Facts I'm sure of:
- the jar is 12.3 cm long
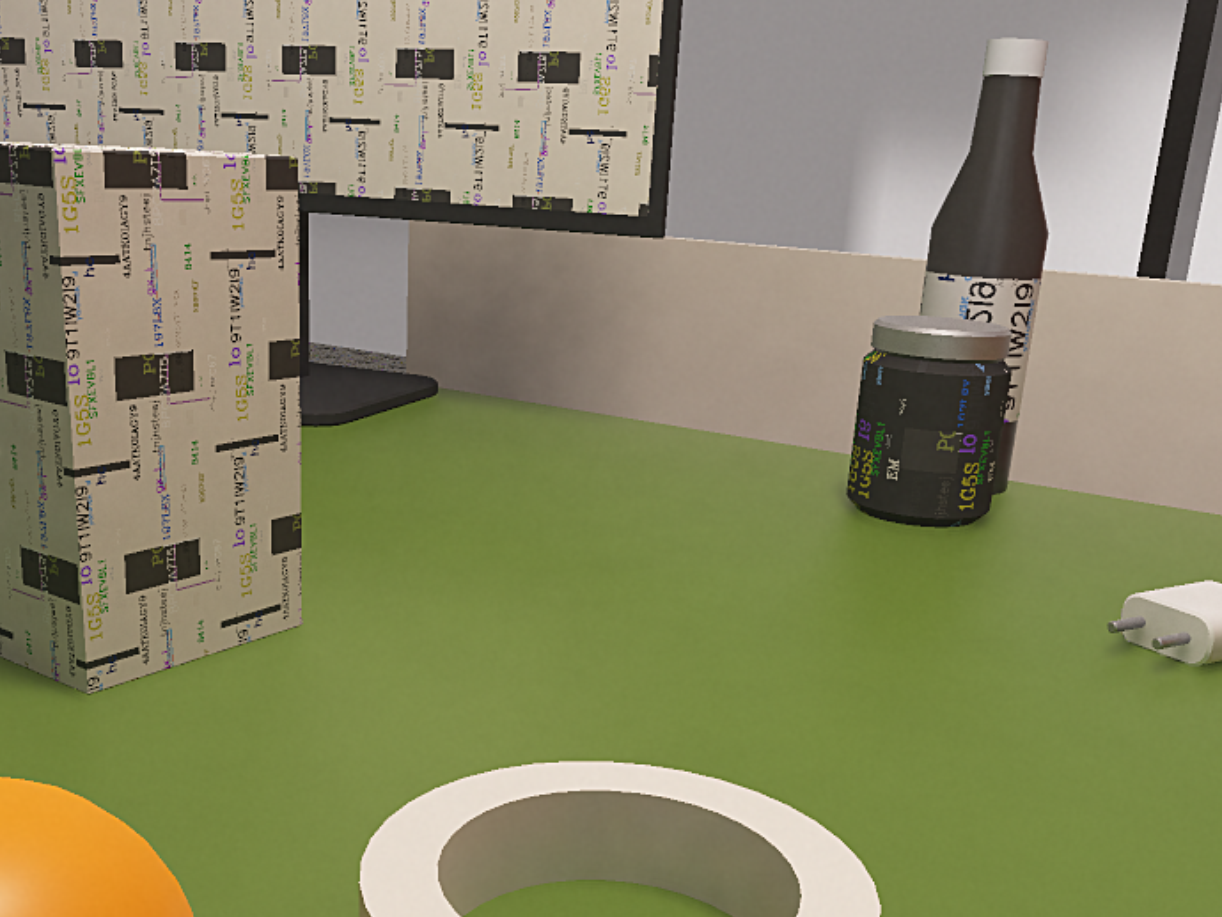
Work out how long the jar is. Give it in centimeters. 12.3
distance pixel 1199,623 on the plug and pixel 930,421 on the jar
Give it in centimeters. 23.8
